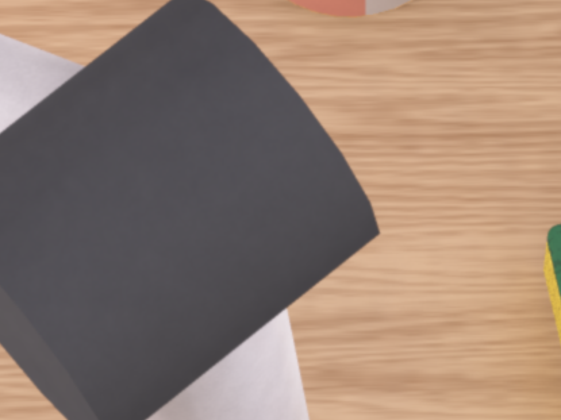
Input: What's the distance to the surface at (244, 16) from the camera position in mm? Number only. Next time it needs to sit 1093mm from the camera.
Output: 1551
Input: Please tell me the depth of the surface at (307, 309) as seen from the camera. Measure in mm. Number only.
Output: 1527
